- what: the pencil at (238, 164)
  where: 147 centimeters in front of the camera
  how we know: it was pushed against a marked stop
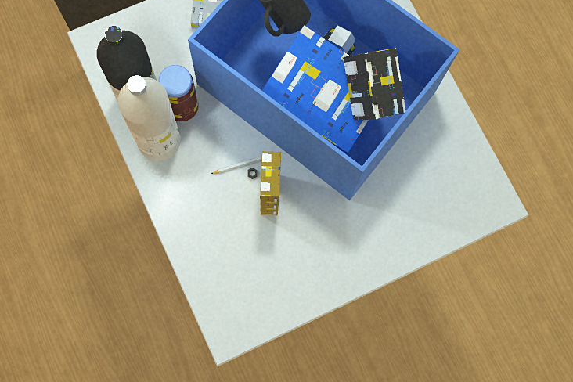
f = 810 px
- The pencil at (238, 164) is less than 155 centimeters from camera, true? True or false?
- True
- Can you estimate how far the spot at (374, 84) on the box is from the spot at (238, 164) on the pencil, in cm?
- 31 centimeters
